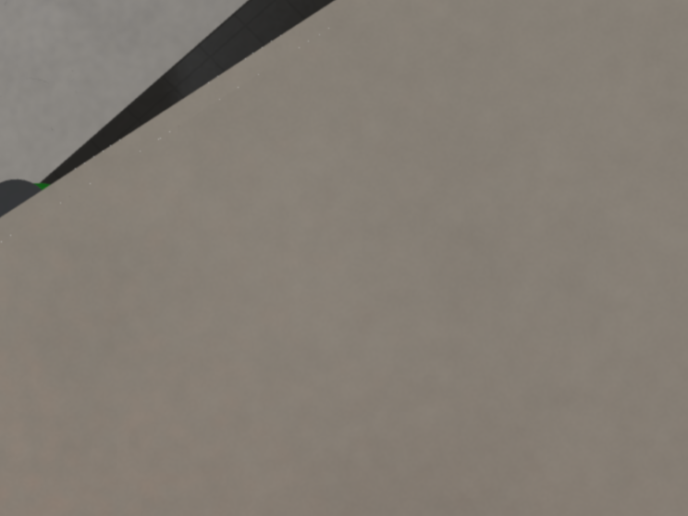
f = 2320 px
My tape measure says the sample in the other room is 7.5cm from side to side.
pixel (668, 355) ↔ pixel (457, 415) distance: 4cm.
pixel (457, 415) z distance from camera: 41.5cm.
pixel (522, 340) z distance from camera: 41.8cm.
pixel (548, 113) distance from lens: 43cm.
